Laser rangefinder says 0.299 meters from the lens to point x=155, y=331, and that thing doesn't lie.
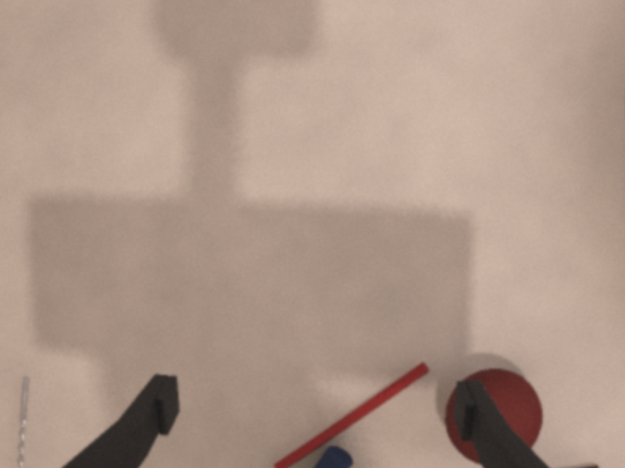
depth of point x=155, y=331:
0.299 meters
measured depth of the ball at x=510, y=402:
0.232 meters
